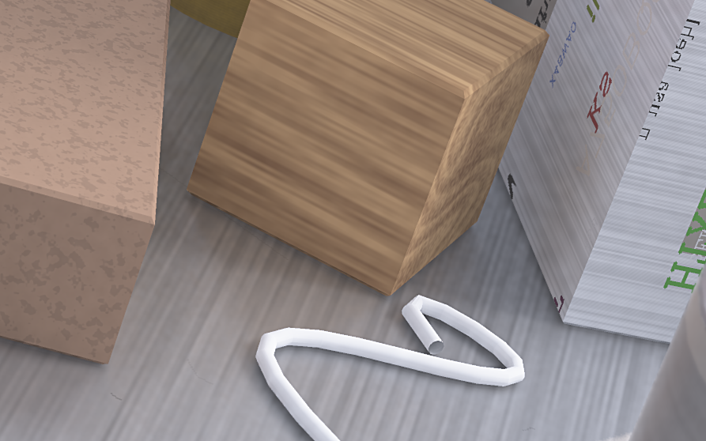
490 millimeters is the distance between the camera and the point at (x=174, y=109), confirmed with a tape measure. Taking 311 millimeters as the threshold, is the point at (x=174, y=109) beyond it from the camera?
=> Yes
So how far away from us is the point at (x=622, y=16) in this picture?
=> 468 millimeters
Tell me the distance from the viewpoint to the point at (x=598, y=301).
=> 467 millimeters
